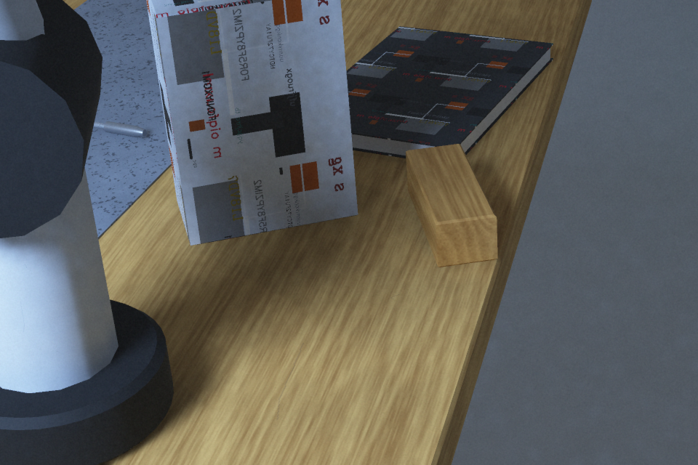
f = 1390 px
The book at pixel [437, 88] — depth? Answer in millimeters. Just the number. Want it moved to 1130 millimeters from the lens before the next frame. 982
